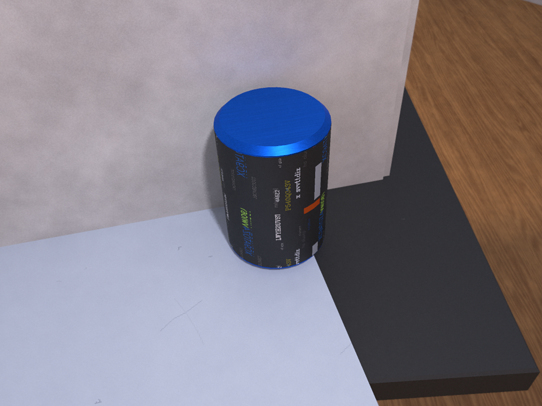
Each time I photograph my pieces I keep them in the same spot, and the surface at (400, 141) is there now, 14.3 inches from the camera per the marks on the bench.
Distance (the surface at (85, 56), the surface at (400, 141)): 8.8 inches
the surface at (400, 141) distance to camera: 14.3 inches
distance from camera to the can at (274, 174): 9 inches
